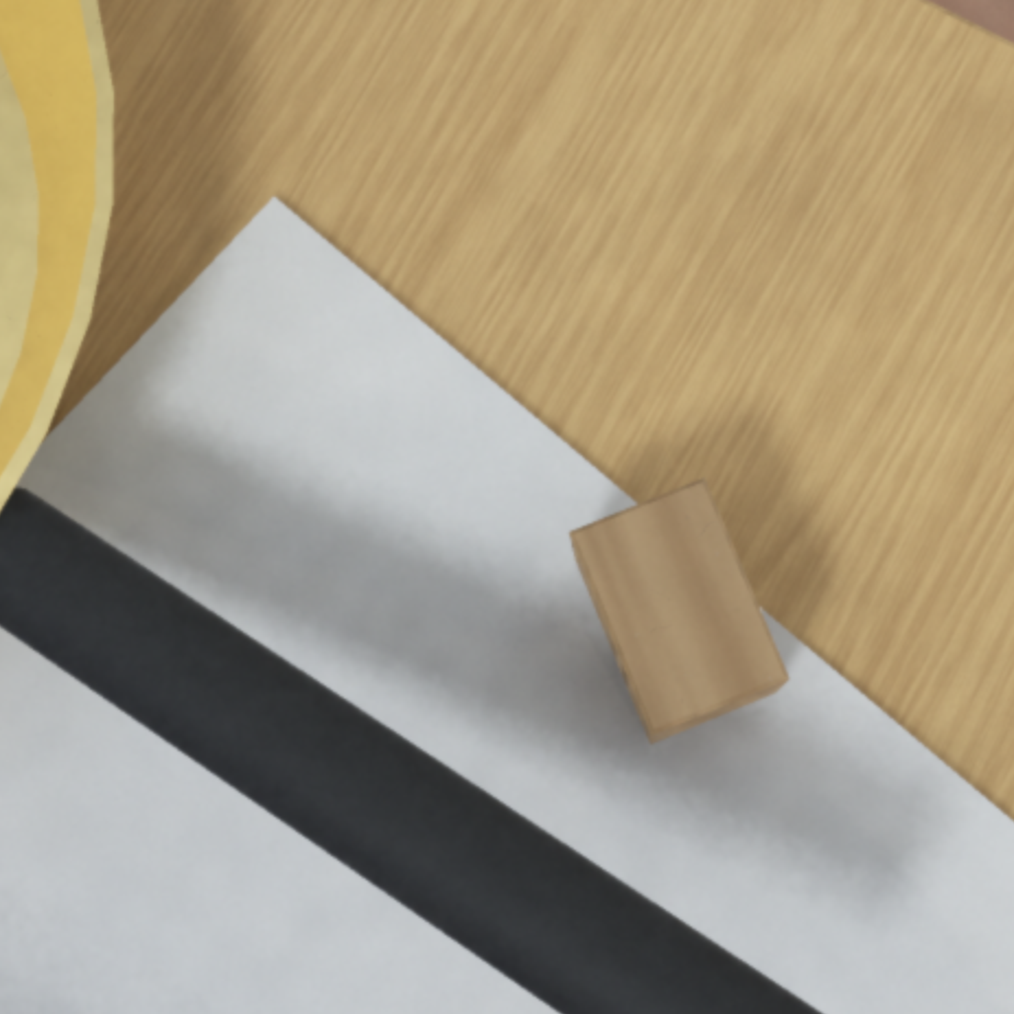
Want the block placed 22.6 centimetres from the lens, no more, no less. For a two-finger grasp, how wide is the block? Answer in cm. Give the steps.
Distance ≈ 30.2 cm
Edges: (607, 639), (748, 581)
Size in the image = √((748 - 607)² + (639 - 581)²) = 152 px
Focal length ≈ 1750 px
Real size = distance × size in the image / focal length = 30.2 × 152 / 1750 = 2.6 cm
